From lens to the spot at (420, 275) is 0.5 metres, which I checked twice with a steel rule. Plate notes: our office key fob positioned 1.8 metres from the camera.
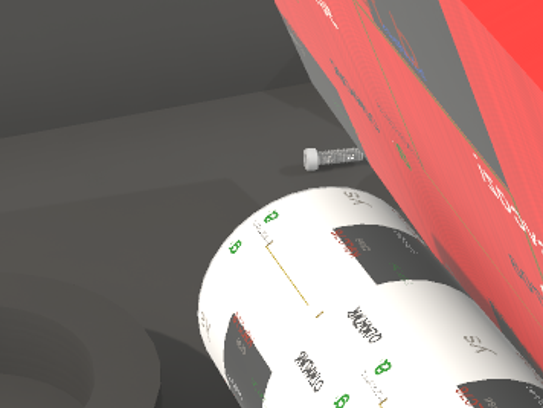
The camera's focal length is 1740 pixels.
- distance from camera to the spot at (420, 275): 0.5 metres
